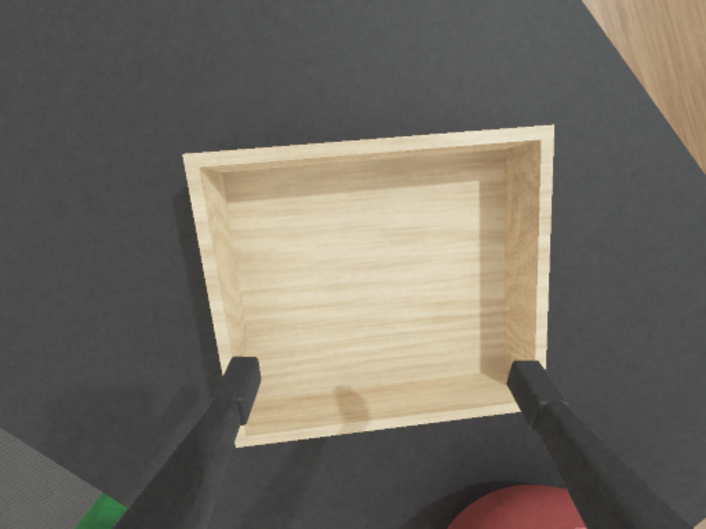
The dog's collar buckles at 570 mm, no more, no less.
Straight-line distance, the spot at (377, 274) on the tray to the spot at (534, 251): 88 mm.
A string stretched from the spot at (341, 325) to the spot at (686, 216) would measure 235 mm.
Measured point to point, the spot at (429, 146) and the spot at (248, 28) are 117 mm apart.
